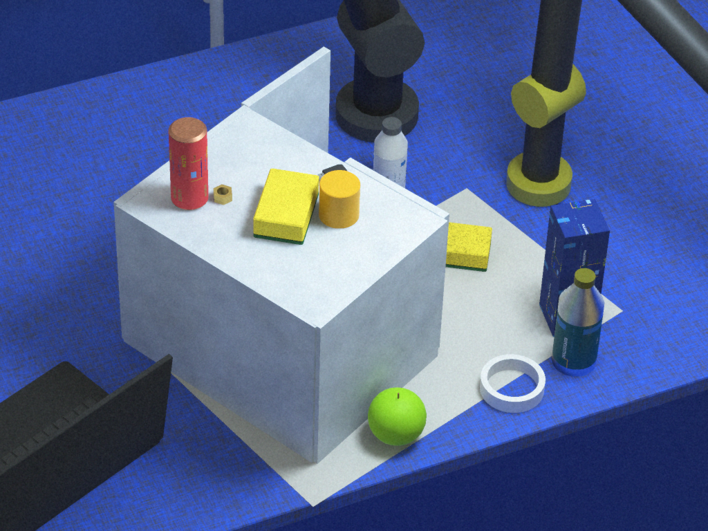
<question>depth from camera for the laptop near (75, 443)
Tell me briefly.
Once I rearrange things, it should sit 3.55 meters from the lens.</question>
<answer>3.22 meters from the camera.</answer>
